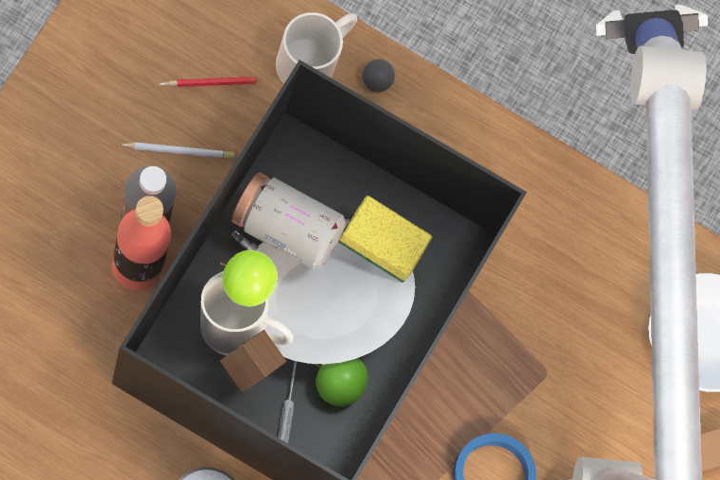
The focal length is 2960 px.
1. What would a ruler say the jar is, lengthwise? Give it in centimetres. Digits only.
12
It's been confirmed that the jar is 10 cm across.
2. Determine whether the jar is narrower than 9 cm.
no
